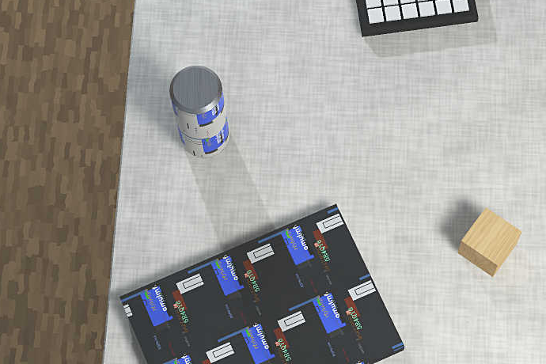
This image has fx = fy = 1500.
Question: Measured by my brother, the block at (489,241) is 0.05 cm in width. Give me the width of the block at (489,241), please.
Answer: Roughly 0.05 meters. The 0.05 cm figure must have the wrong number or unit.

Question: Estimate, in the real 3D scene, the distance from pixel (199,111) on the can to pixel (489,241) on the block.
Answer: It's about 0.33 meters.

